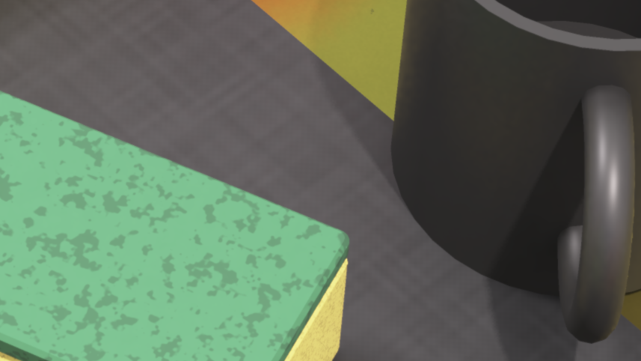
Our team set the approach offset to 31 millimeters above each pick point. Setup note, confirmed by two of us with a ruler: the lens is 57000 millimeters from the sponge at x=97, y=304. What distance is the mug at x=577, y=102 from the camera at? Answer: Close to 764 millimeters.
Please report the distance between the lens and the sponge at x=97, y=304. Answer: About 758 millimeters, going by the photo. Is 57000 millimeters a typo?
